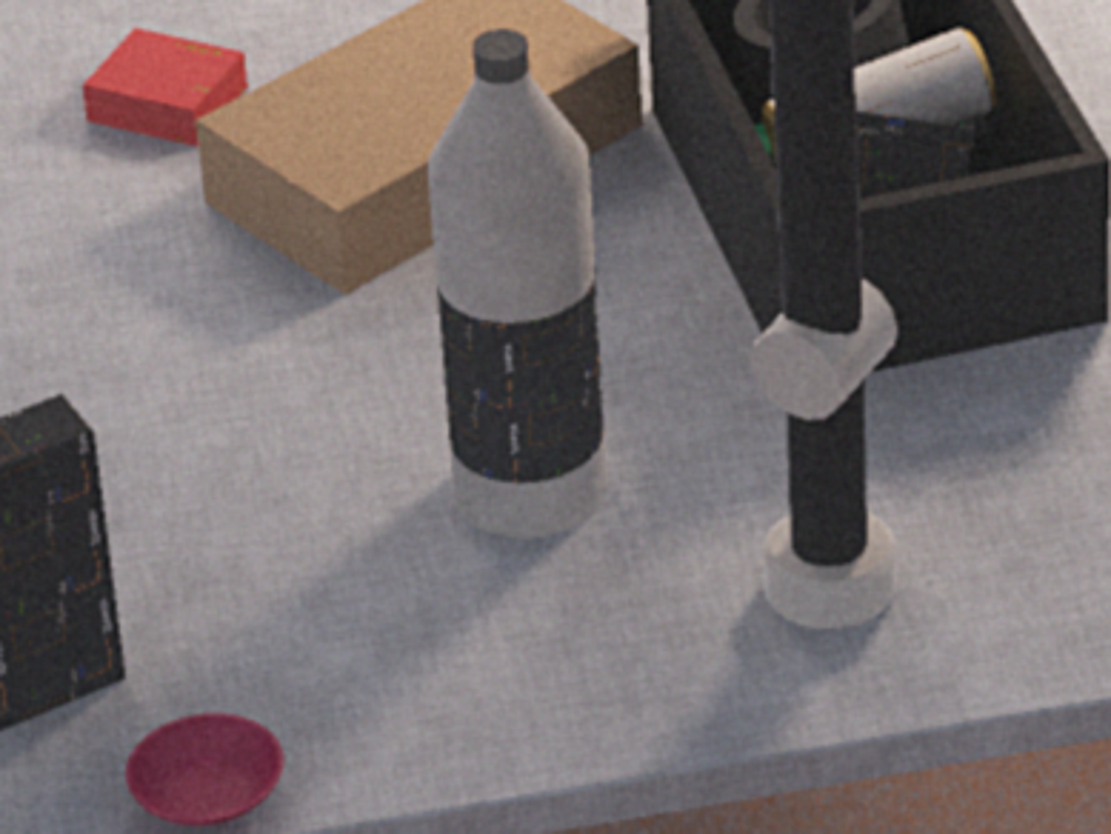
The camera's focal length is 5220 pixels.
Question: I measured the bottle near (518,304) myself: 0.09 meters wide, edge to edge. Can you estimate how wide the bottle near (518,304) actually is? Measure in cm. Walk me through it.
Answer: Physical size ≈ 9.0 cm (as stated)
Answer: 9.0 cm
